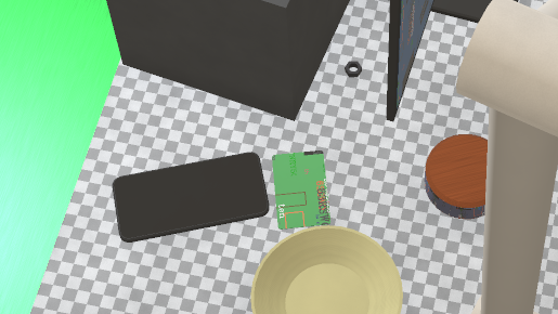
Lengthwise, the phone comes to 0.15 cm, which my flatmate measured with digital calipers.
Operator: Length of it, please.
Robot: About 0.15 m, going by the photo. Is 0.15 cm a typo?
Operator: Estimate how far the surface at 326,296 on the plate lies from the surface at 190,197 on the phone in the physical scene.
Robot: 0.18 m
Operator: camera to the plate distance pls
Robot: 1.49 m
